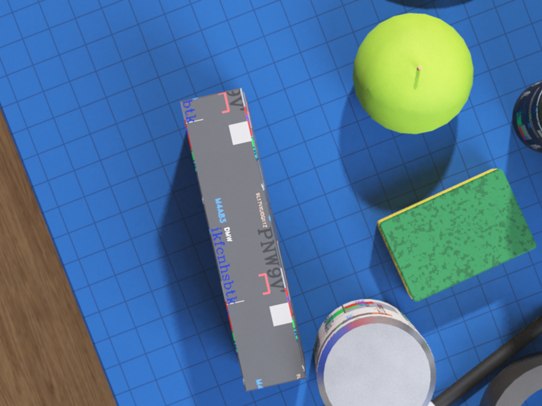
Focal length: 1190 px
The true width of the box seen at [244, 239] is 4.1 cm.
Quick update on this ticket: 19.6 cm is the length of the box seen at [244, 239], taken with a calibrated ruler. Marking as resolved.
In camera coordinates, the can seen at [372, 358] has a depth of 76.6 cm.
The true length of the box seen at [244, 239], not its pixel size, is 19.6 cm.
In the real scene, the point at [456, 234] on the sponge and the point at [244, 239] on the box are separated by 16 cm, point to point.
